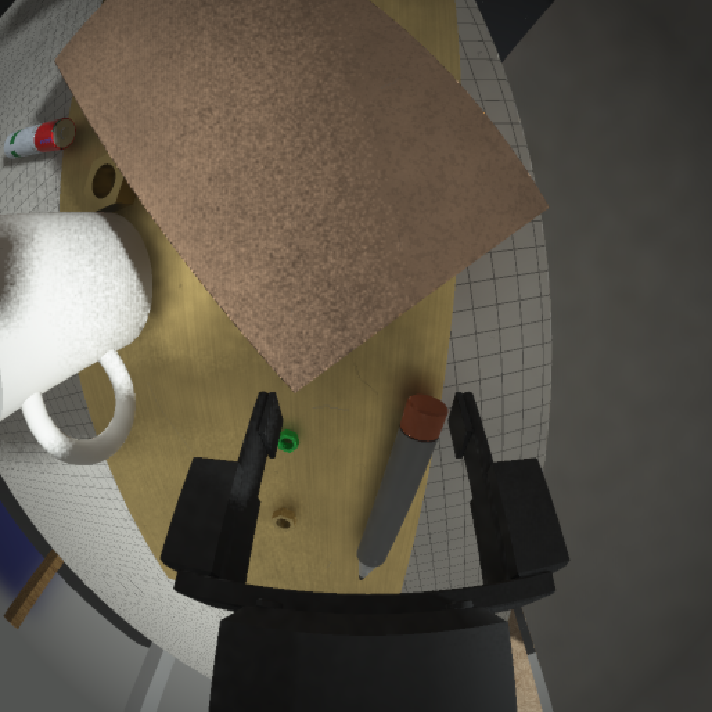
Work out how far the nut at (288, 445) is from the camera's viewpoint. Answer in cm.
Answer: 15.1
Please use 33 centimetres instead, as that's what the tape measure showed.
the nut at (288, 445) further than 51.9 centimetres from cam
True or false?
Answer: false
